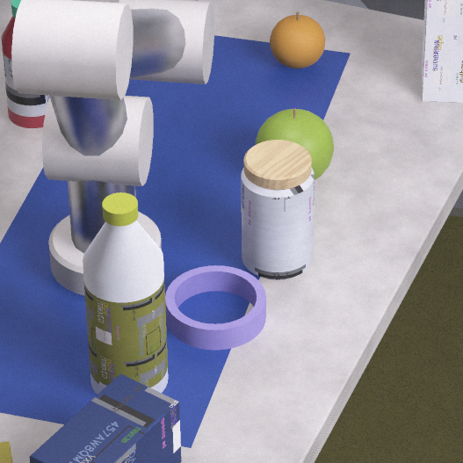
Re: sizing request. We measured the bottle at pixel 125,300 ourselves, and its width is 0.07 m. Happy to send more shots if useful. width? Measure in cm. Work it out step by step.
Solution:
Real size = 7.0 cm (your figure)
So the width is 7.0 cm.
